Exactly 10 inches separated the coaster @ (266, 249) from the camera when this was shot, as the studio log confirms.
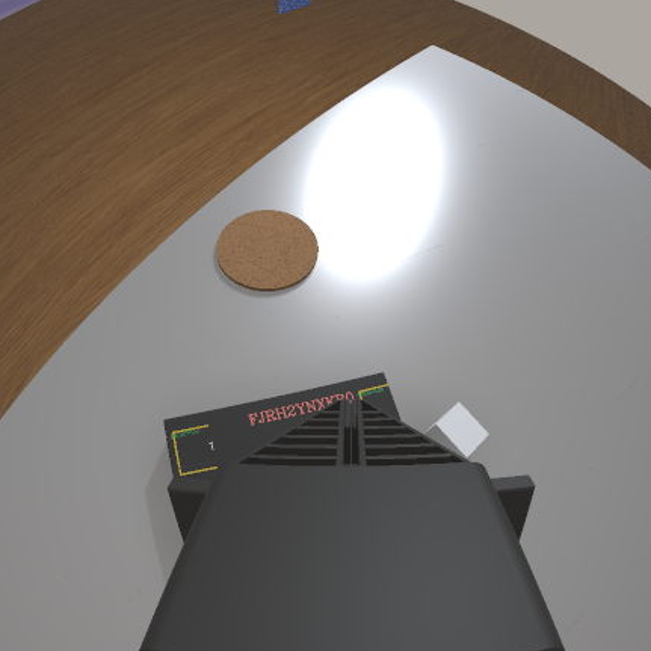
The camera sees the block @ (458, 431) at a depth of 7.5 inches.
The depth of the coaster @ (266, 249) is 10 inches.
